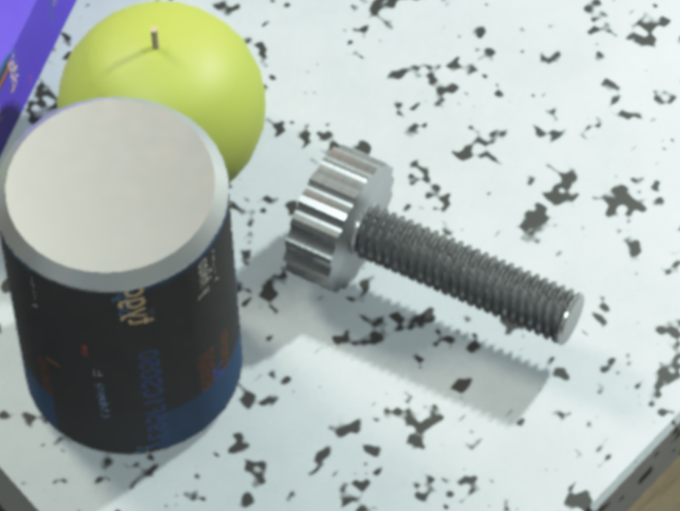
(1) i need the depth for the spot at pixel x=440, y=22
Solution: around 126 centimetres
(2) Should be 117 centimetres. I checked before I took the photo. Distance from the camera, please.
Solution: 117 centimetres
